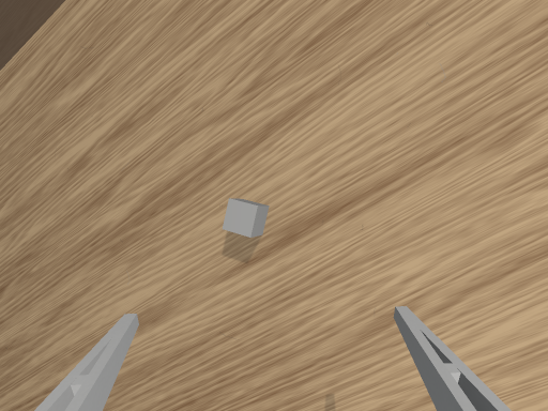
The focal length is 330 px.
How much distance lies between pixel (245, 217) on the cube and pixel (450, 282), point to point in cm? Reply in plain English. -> That's roughly 11.2 centimeters.
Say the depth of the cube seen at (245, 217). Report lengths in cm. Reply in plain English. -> It's 18.8 centimeters away.
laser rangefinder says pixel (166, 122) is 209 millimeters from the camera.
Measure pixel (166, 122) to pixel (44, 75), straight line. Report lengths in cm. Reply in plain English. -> 11.6 centimeters
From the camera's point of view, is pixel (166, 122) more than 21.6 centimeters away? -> No
